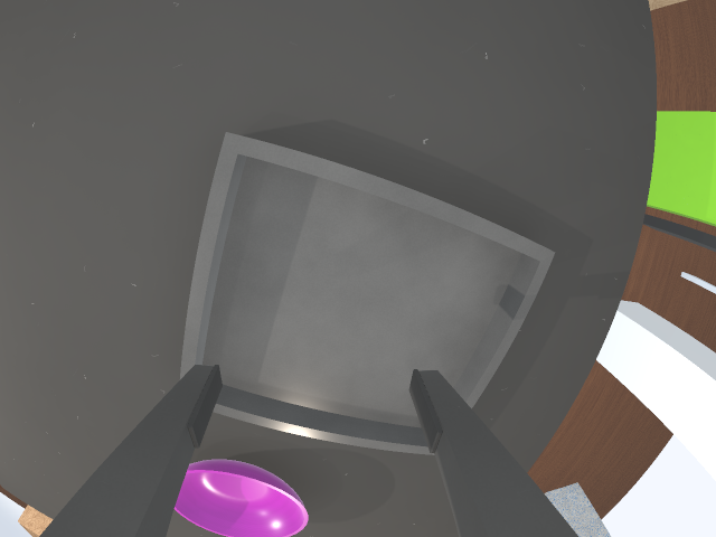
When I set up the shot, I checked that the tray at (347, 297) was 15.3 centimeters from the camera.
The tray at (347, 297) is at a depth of 15.3 centimeters.
